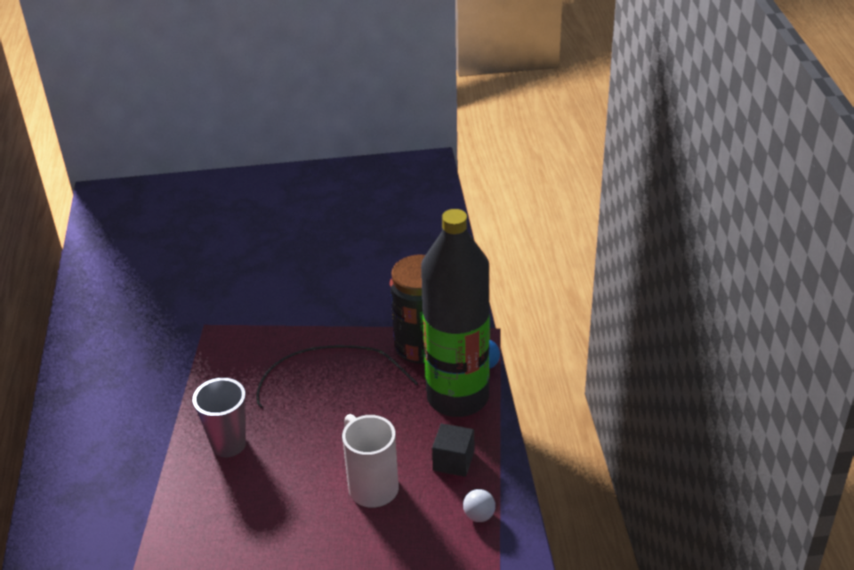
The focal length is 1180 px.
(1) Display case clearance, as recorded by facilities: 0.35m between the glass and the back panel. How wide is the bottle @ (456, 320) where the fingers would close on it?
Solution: The bottle @ (456, 320) has a width of 0.08m.
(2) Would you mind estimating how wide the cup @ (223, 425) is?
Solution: The physical width of the cup @ (223, 425) comes out to 0.06m.
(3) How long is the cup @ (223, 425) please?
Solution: The span of the cup @ (223, 425) along its longest direction is 0.1m.
